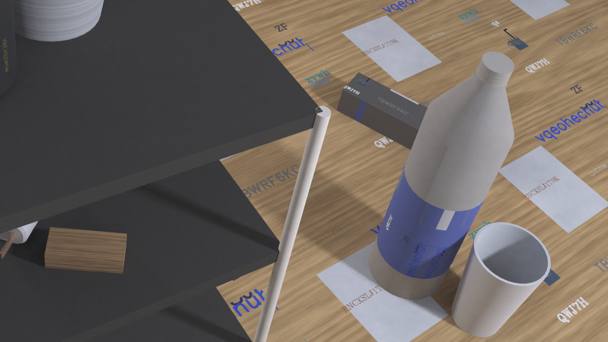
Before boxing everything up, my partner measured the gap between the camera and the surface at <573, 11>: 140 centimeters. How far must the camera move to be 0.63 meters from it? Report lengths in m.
0.77 meters
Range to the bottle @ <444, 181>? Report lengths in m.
0.818 meters
